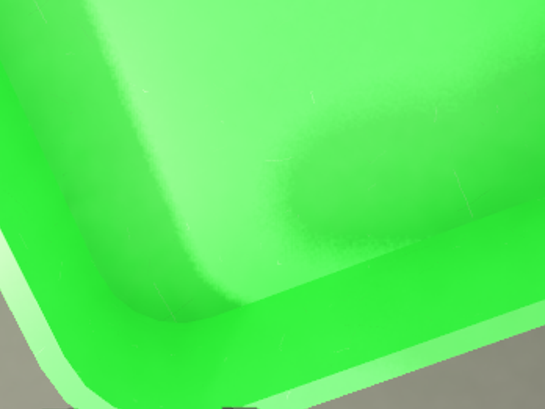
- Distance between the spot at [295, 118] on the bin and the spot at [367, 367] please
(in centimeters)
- About 10 cm.
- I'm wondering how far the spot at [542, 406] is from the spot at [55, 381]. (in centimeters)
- About 21.7 cm.
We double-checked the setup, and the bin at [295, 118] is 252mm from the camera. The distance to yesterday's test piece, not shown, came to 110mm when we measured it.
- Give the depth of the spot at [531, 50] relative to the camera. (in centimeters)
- About 25.7 cm.
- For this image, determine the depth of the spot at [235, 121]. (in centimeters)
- About 25 cm.
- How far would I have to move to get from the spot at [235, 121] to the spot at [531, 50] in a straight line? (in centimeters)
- About 11.1 cm.
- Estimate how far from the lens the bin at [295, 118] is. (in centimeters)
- 25.2 cm.
